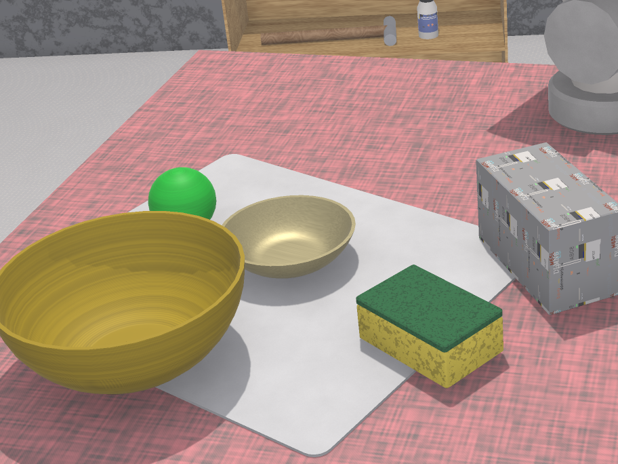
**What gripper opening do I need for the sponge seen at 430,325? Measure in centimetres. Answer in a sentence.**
The sponge seen at 430,325 measures 6.8 cm across.

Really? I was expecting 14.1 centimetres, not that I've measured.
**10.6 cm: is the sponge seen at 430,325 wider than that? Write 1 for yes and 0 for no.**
0

